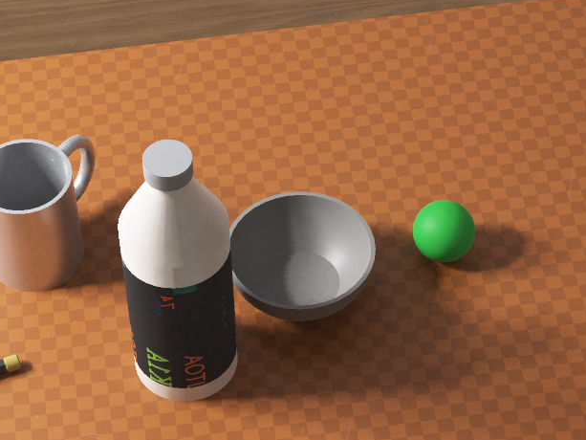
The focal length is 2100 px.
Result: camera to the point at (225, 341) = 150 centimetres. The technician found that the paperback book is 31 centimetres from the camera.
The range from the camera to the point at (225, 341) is 150 centimetres.
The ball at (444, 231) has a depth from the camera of 157 centimetres.
